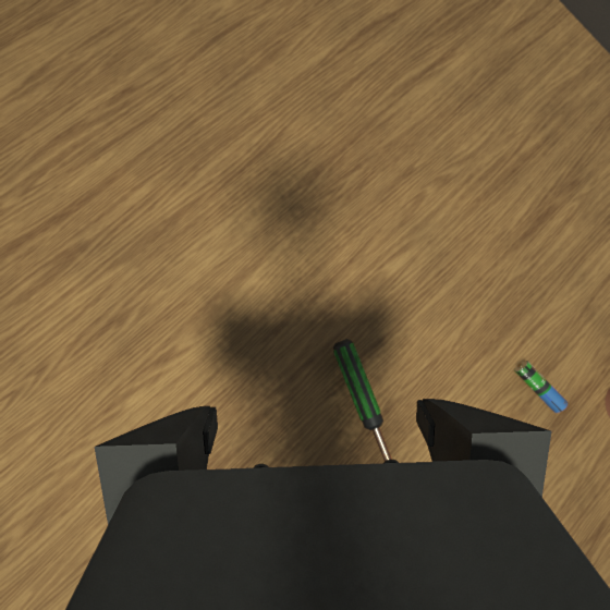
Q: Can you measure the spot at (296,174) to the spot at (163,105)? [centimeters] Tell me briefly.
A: About 12.7 centimeters.
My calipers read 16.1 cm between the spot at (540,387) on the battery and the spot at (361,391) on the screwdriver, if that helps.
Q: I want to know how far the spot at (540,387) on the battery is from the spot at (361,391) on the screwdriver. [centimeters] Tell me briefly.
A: 16.1 centimeters
